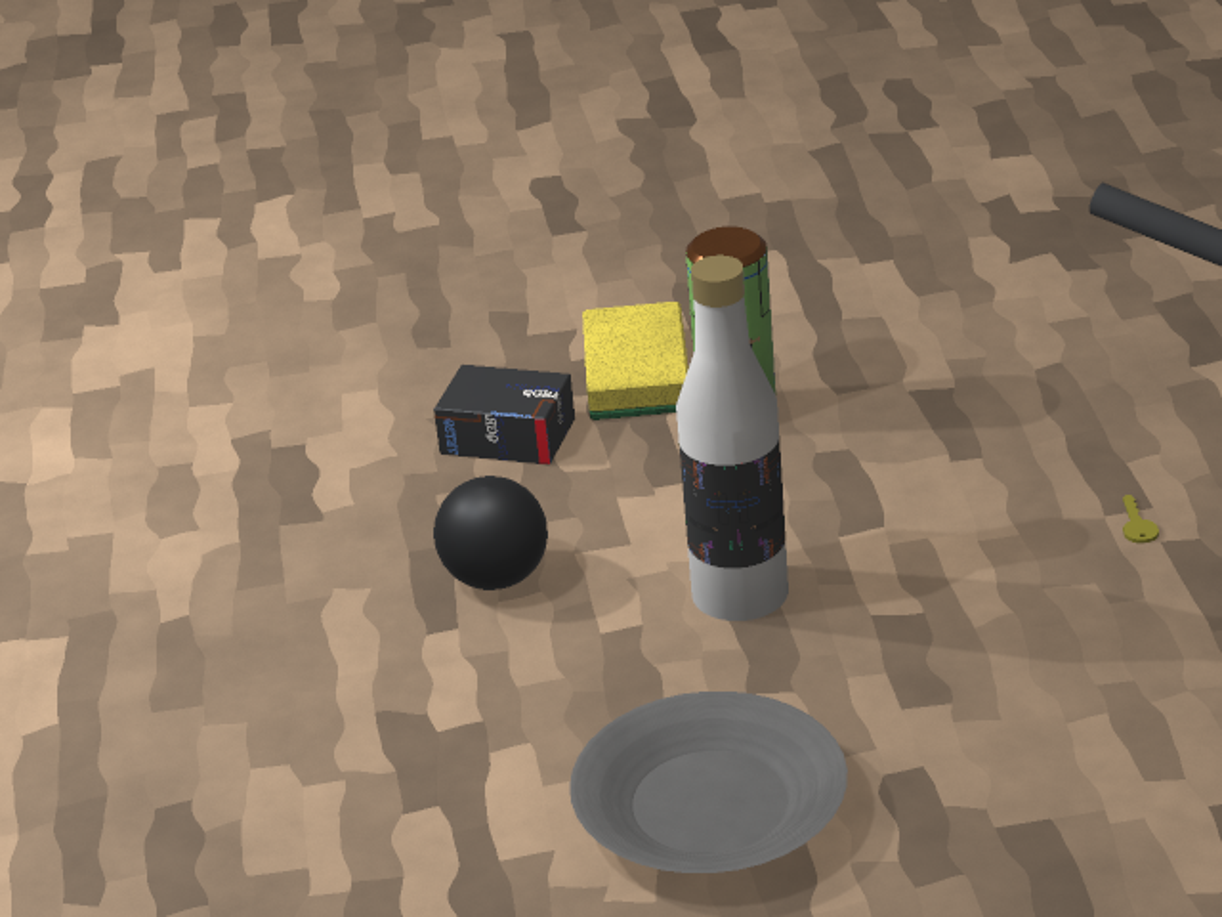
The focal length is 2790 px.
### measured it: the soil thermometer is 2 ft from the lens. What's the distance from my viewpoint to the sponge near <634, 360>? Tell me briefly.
The range from the camera to the sponge near <634, 360> is 6 ft.

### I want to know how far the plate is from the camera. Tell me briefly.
Measured from the camera, the plate is 5 ft away.

